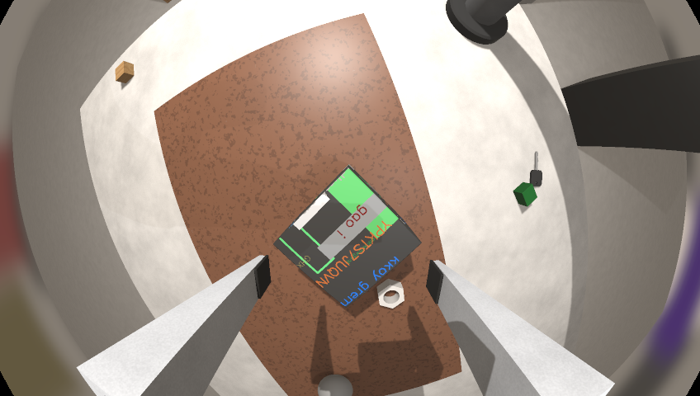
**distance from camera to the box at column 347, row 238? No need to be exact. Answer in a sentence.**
The box at column 347, row 238 sits 8 inches from the camera.

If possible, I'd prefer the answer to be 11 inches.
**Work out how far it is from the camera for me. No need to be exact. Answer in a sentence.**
Along the camera's viewing axis, the box at column 347, row 238 is 8 inches out.

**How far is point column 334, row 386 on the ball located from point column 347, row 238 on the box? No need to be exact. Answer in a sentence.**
In the real scene, point column 334, row 386 on the ball and point column 347, row 238 on the box are separated by 11 inches, point to point.

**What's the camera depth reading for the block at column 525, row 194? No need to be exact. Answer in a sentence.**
Measured from the camera, the block at column 525, row 194 is 10 inches away.

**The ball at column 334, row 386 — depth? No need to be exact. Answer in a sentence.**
The camera sees the ball at column 334, row 386 at a depth of 11 inches.

